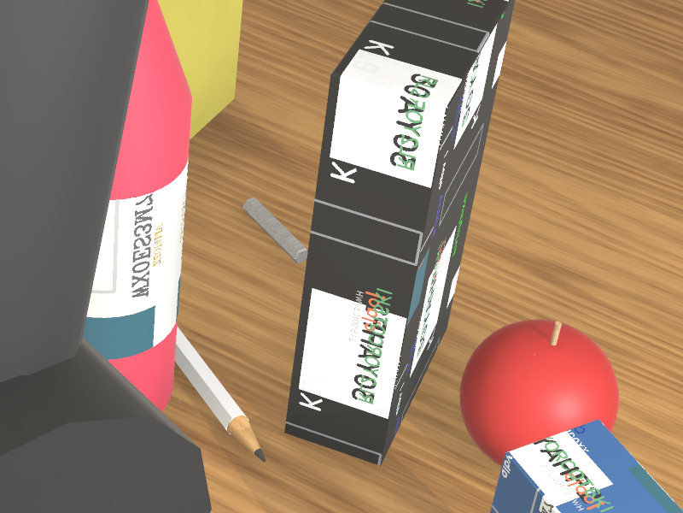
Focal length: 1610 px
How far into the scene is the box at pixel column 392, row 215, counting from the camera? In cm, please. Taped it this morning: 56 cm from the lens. 56 cm
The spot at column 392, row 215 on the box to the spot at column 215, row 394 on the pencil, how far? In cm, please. 12.6 cm
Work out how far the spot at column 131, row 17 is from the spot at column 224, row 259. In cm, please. 40.9 cm
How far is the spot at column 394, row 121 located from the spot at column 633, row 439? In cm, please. 20.1 cm
